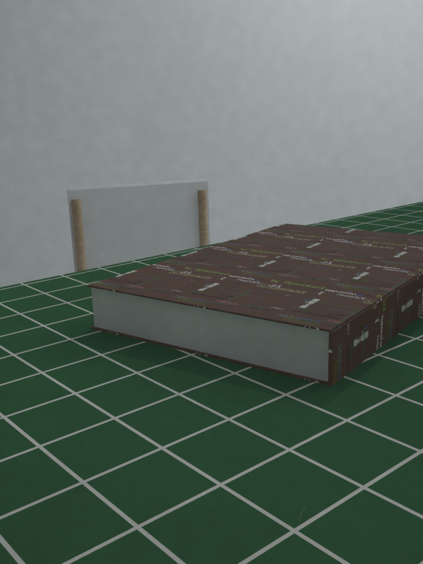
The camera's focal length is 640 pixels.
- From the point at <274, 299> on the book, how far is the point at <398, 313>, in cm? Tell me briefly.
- Around 7.8 centimeters, point to point.
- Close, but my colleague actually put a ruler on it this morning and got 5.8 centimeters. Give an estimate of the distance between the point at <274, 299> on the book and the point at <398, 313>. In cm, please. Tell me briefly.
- Straight line: 5.8 centimeters.
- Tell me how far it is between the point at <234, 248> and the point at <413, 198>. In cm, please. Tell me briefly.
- Straight line: 200.5 centimeters.
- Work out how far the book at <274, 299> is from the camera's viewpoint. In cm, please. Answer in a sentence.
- That's 26.9 centimeters.
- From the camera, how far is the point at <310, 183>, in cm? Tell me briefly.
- 209.2 centimeters.
